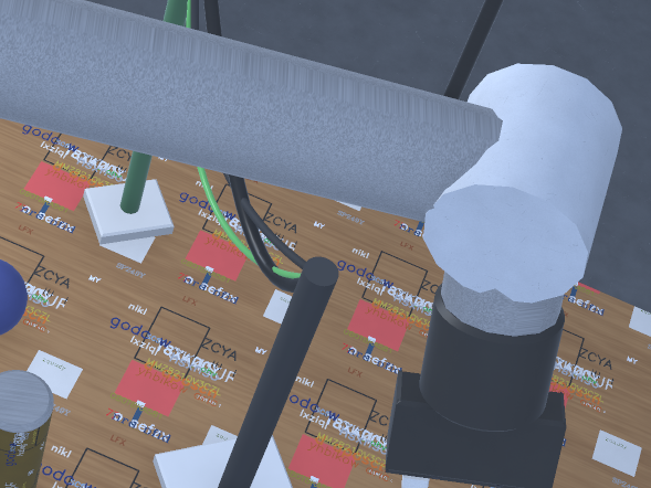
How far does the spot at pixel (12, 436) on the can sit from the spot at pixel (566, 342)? 56 cm
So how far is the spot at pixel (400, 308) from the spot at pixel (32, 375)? 41 cm
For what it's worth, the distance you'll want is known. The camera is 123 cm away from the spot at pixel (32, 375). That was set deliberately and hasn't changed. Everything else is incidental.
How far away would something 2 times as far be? 246 cm
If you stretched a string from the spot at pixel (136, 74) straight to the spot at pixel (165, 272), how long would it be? 75 cm
